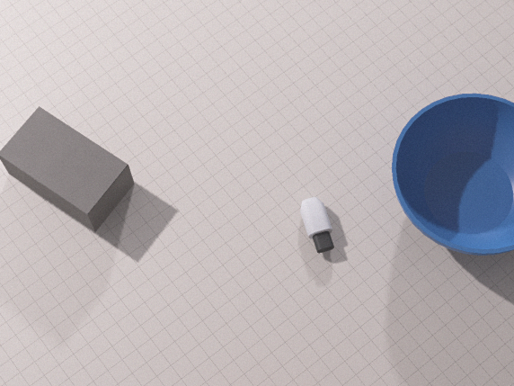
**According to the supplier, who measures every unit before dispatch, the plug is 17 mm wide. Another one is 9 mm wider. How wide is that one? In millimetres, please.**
That comes to 26 mm.

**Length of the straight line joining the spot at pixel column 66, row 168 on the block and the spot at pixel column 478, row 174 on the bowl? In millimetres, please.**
It comes to 292 mm.

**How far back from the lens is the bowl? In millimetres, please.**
723 mm from the camera.

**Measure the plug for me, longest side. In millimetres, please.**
It's 39 mm long.

